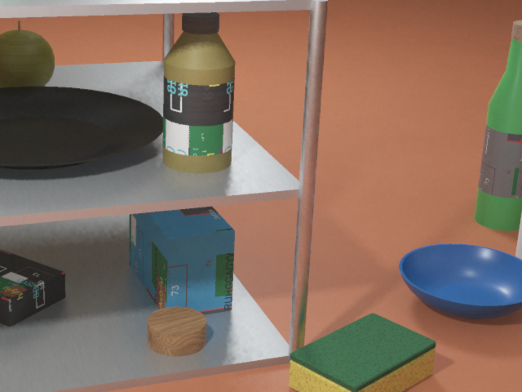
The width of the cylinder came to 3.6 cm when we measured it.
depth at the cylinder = 65.3 cm
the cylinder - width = 3.6 cm
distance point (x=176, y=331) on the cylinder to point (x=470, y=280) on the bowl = 23.9 cm
